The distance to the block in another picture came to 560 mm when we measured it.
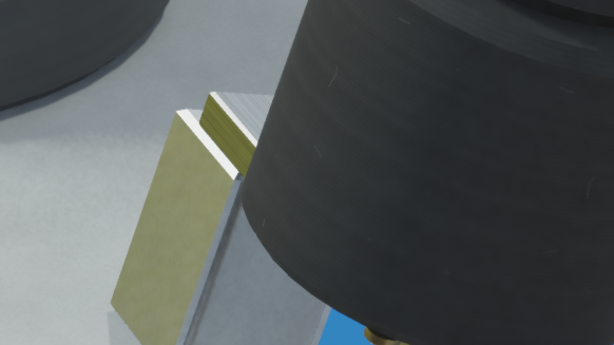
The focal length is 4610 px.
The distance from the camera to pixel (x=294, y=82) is 601 mm.
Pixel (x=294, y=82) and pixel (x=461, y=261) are 34 mm apart.
